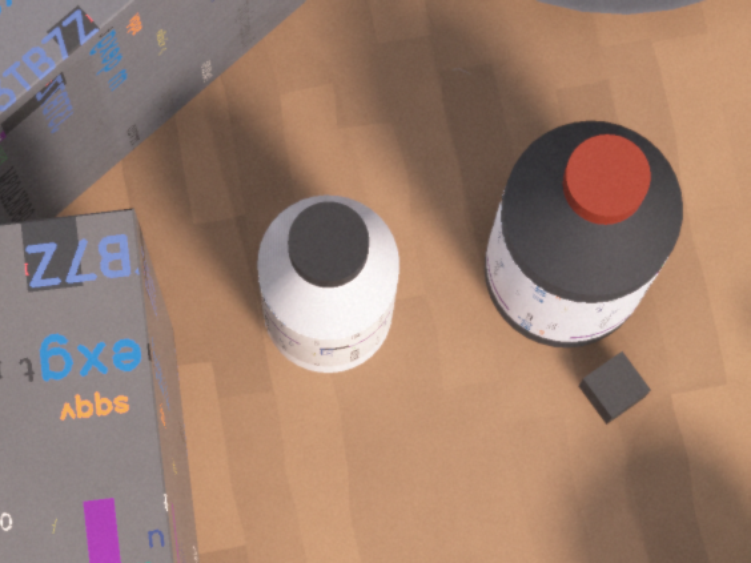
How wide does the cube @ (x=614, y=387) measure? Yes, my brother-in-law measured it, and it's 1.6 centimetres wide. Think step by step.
Actual span = 1.6 cm (your figure)
So the width is 1.6 cm.
